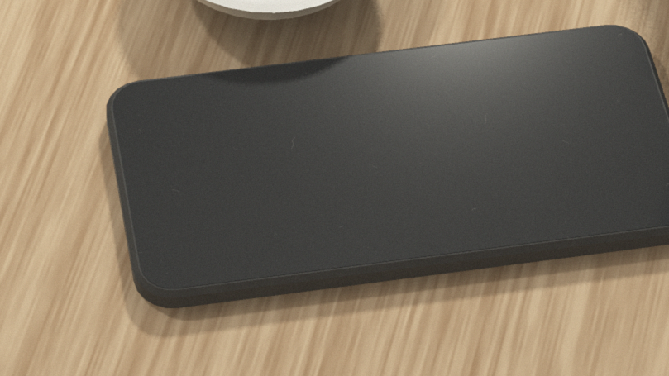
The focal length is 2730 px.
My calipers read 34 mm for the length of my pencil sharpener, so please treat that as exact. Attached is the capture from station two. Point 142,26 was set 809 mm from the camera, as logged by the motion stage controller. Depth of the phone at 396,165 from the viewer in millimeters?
Approx. 770 mm.
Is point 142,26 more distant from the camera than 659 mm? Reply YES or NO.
YES.
